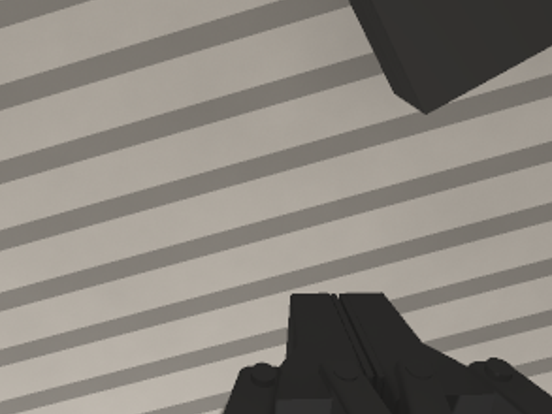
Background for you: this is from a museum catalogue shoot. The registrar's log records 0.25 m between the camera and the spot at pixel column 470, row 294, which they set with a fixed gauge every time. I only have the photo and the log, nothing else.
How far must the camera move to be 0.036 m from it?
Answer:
It works out to 0.214 m.
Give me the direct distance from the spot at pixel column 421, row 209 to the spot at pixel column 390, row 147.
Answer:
Straight line: 0.032 m.
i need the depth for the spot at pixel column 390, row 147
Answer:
That's 0.211 m.
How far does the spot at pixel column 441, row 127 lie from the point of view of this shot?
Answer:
0.21 m from the camera.
